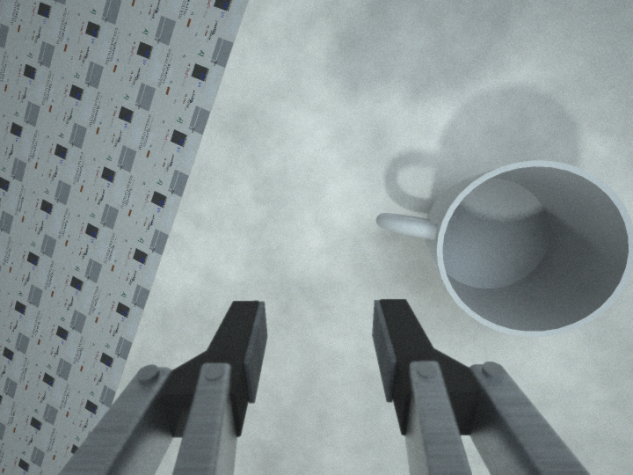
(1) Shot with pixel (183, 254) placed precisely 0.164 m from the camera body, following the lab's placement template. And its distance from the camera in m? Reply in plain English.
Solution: That's 0.164 m.
